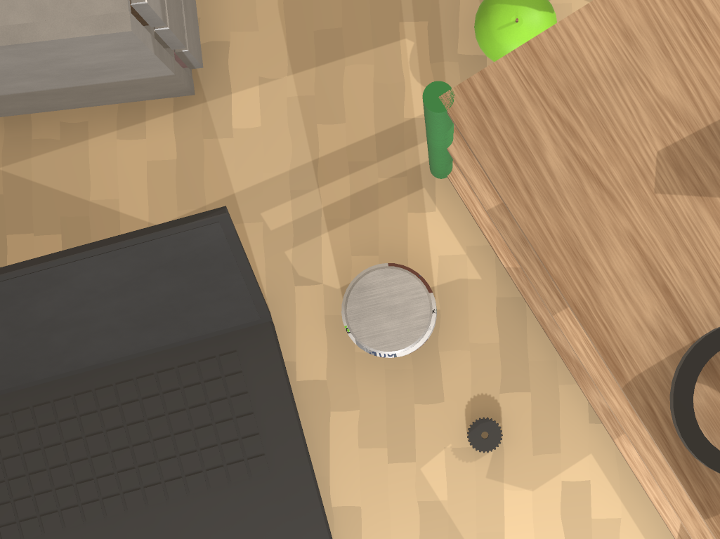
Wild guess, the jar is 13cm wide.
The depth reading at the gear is 224cm.
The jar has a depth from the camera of 212cm.
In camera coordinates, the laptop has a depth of 224cm.
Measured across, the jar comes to 8cm.
